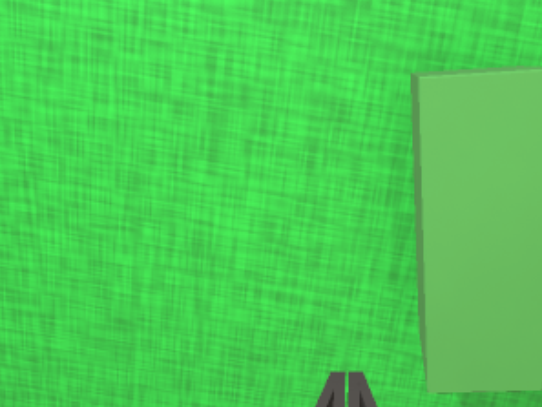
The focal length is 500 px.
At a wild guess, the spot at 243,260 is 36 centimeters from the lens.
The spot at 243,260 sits 28.8 centimeters from the camera.
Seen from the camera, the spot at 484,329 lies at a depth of 20.8 centimeters.
